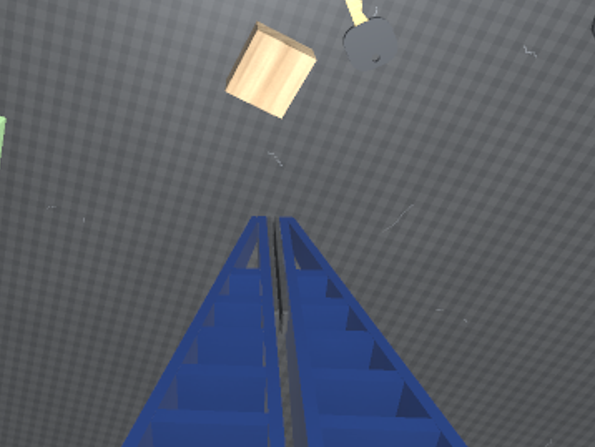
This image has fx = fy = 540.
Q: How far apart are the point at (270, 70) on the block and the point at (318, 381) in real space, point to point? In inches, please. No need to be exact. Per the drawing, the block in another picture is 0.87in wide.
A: Around 7in.
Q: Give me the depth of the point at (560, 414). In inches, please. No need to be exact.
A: Around 16in.
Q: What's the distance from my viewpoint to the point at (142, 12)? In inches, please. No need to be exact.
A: Around 9in.
